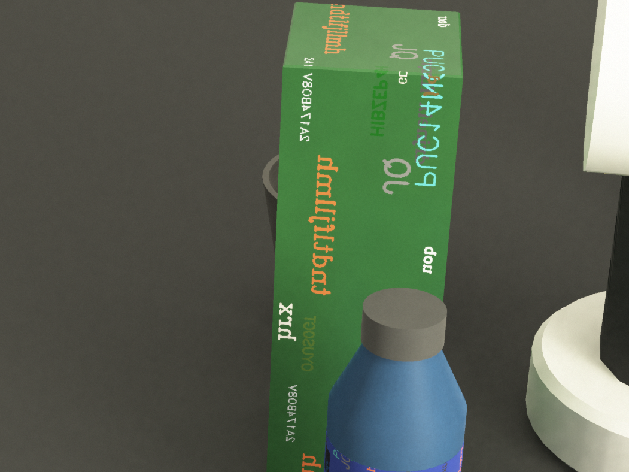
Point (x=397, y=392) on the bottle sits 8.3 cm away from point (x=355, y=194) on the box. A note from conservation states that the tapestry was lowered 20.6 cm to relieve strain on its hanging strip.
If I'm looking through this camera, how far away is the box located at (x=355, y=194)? 63 cm from the camera.
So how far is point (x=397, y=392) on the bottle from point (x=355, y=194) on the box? It comes to 8.3 cm.
